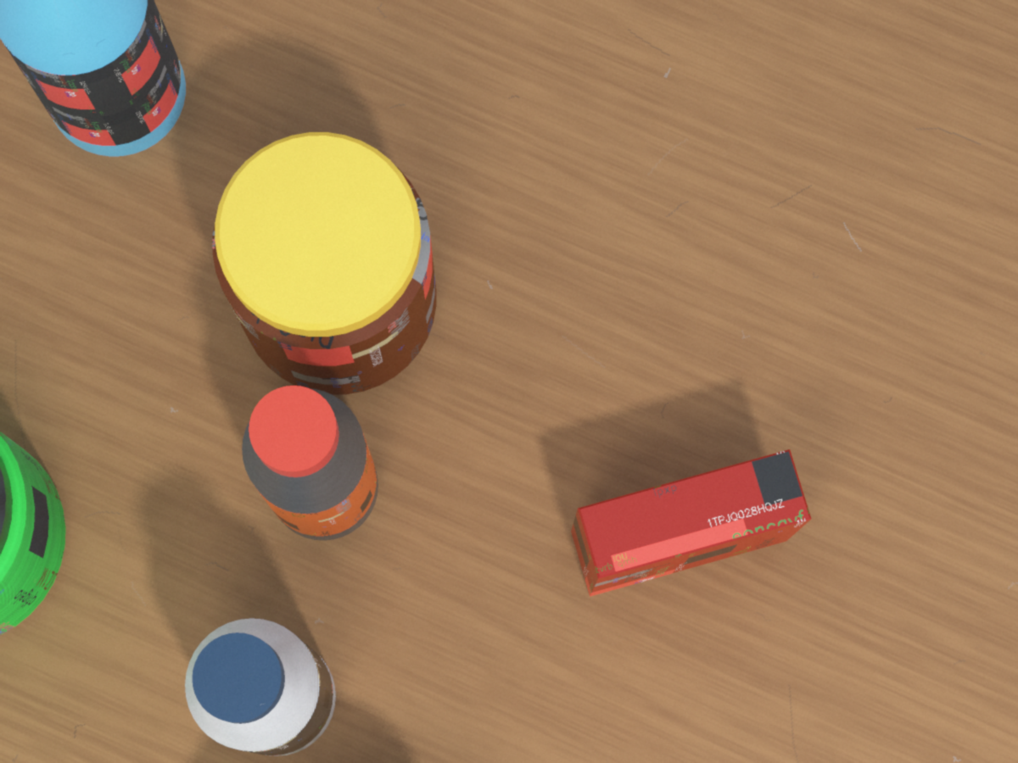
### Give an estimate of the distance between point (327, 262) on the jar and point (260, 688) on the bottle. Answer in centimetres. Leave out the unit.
15.6

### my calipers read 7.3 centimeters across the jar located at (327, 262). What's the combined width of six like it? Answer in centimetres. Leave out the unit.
43.8

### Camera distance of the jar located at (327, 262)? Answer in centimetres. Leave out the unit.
70.9

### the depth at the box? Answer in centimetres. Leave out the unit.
73.4

